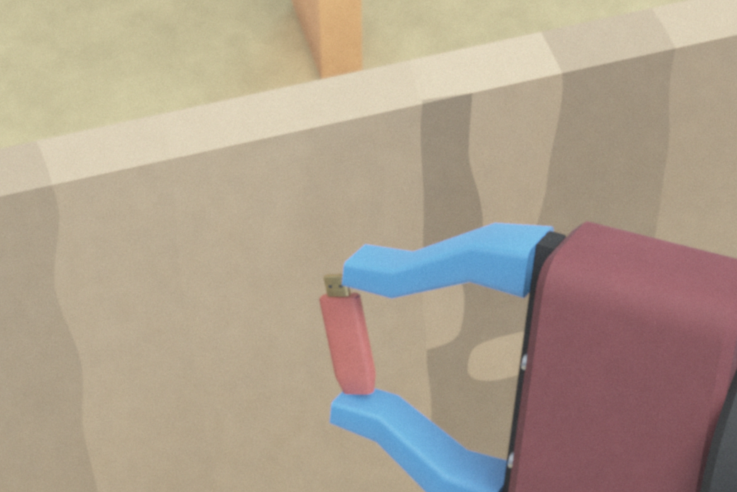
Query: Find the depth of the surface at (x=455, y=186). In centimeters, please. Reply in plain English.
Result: Measured from the camera, the surface at (x=455, y=186) is 71.4 centimetres away.
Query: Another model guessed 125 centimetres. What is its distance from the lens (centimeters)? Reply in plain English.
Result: The range from the camera to the surface at (x=455, y=186) is 71.4 centimetres.
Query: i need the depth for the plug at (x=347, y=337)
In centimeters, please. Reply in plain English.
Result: The plug at (x=347, y=337) sits 65.5 centimetres from the camera.
